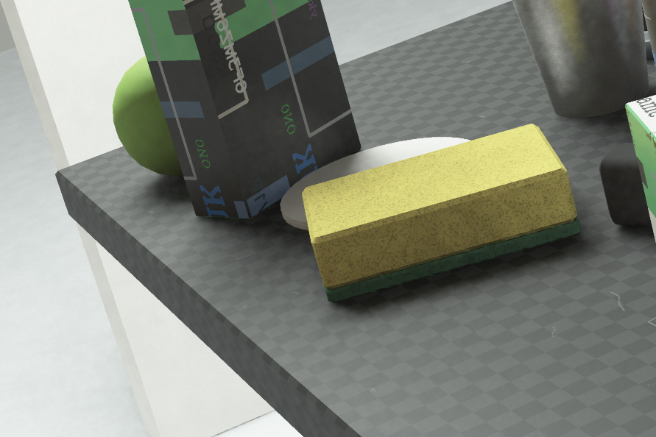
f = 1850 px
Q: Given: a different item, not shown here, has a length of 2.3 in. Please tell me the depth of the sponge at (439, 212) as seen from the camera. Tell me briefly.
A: Its depth is about 30.2 in.
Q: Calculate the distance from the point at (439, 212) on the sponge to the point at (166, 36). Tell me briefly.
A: Around 7.6 in, point to point.
